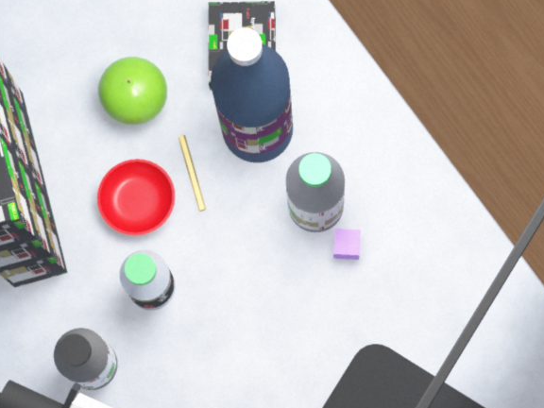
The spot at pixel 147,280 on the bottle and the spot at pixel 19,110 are 0.23 m apart.
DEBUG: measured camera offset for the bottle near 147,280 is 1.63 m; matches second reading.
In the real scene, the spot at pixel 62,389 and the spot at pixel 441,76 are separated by 1.08 m, point to point.
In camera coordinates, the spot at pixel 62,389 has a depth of 1.73 m.
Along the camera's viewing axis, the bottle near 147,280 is 1.63 m out.
